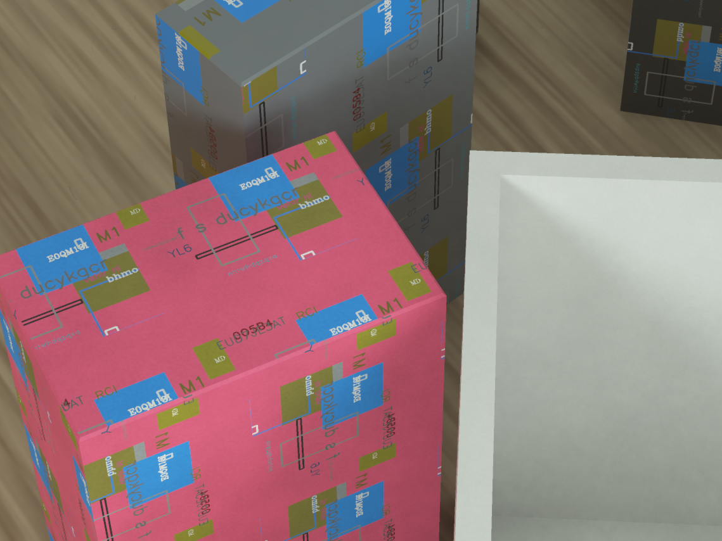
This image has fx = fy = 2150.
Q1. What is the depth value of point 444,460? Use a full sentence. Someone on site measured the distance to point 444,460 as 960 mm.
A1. Point 444,460 is at a depth of 960 mm.

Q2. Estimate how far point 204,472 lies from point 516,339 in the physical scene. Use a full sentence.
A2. In the real scene, point 516,339 and point 204,472 are separated by 150 mm, point to point.

